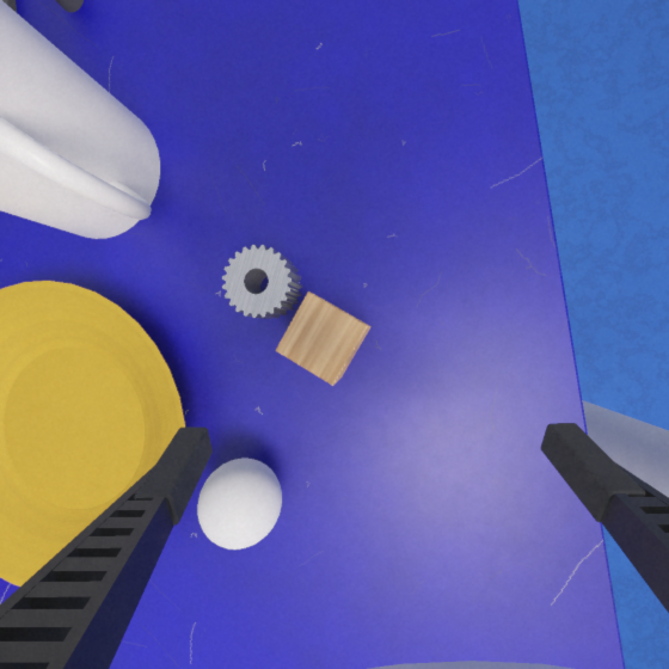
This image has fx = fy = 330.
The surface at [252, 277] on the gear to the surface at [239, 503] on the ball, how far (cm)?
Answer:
about 11.4 cm
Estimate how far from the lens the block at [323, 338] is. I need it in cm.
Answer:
about 15.8 cm
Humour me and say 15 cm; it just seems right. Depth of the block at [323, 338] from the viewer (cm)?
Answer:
about 15.8 cm
